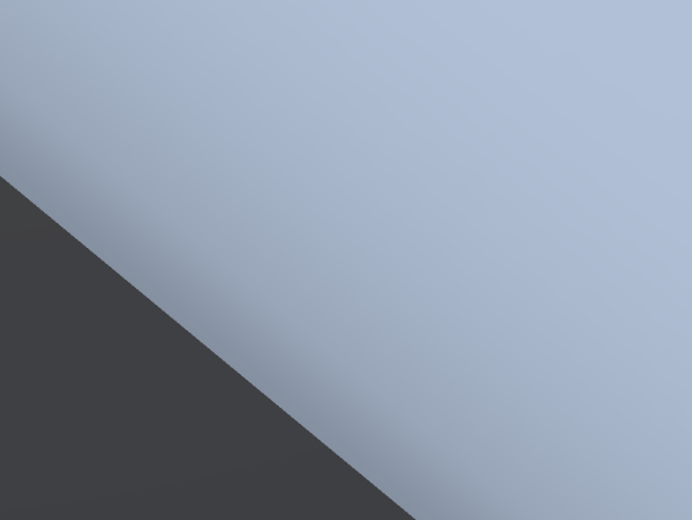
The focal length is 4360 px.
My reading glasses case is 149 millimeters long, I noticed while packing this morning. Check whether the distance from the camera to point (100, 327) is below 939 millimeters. Yes
